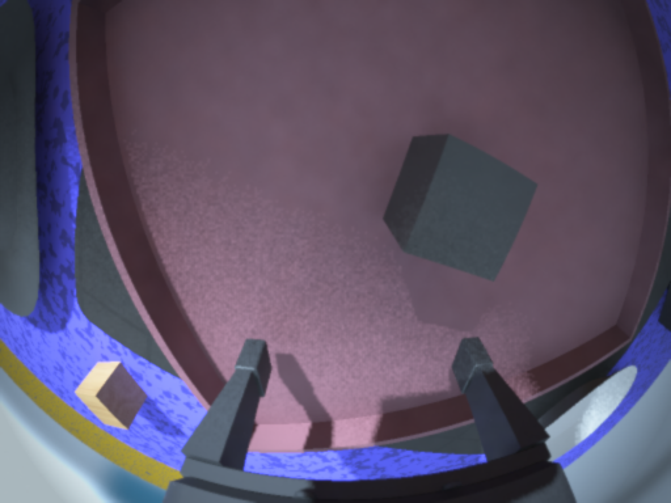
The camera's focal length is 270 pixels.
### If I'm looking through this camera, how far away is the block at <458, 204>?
Roughly 58 mm.

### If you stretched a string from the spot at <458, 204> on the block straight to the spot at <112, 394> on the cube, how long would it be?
Approximately 205 mm.

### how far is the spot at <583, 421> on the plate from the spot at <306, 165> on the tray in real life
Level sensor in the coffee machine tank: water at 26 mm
It's about 379 mm.

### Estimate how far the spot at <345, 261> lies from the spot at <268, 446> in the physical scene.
approx 118 mm

